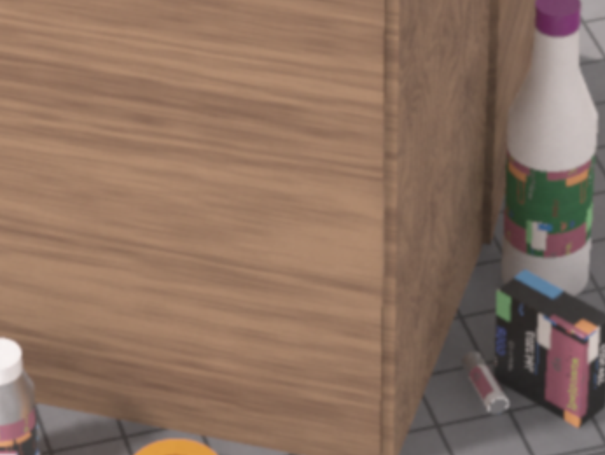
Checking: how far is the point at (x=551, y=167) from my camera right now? ~2.25 m
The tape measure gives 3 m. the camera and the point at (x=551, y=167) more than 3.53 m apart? No
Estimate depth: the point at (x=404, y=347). ~2.88 m
